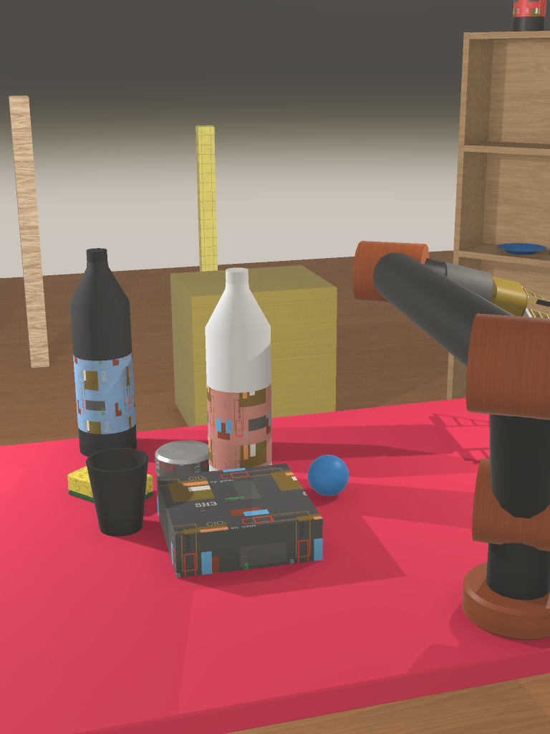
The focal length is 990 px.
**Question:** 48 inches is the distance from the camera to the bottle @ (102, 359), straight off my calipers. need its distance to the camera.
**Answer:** 48 inches

